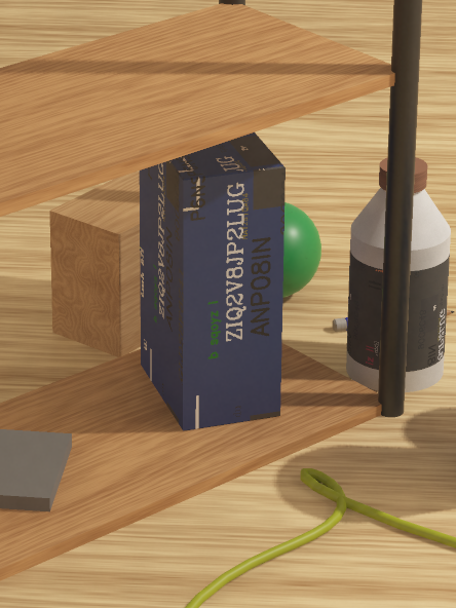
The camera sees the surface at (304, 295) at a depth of 6 feet.
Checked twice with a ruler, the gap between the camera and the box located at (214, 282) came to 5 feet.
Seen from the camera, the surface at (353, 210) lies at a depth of 6 feet.
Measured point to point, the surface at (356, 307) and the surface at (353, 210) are 1 foot apart.
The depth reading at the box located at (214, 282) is 5 feet.
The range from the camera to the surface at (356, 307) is 5 feet.
